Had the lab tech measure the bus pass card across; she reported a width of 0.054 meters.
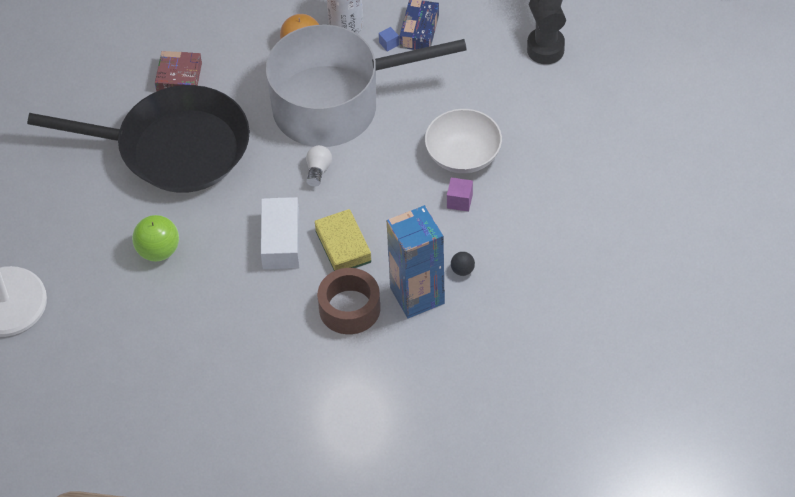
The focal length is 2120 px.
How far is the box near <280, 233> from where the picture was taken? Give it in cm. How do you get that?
Actual span ≈ 6.7 cm
Edges: (261, 233), (299, 233)
Span in the image = 299 − 261 = 38 px
Depth = focal length × actual span / span in the image = 2120 × 6.7 / 38 = 373.8 cm
